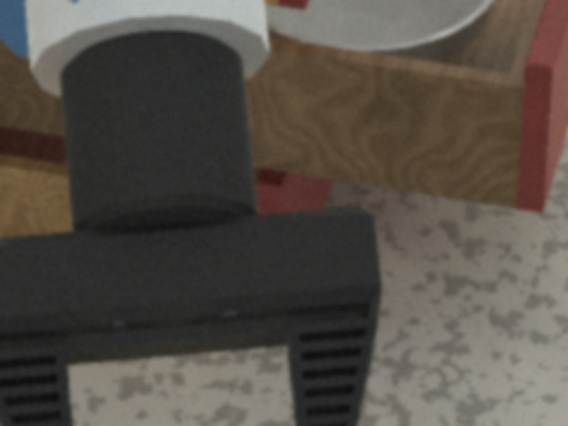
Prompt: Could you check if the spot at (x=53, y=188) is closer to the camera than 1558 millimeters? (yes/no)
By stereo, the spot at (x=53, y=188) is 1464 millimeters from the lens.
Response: Yes

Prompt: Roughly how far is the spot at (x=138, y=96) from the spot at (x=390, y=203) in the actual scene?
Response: Straight line: 570 millimeters.

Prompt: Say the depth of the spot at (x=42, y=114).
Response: That's 1441 millimeters.

